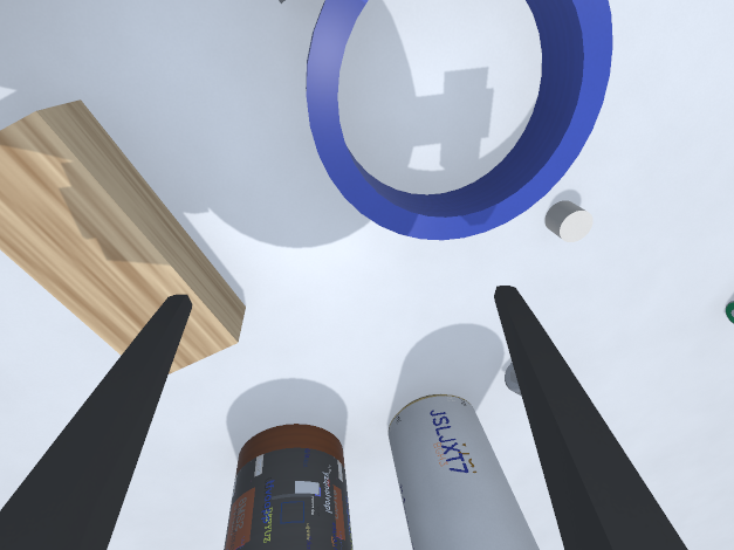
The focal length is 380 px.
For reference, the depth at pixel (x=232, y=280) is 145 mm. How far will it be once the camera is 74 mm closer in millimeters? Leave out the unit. 71
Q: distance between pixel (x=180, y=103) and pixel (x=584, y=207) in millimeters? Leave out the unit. 147
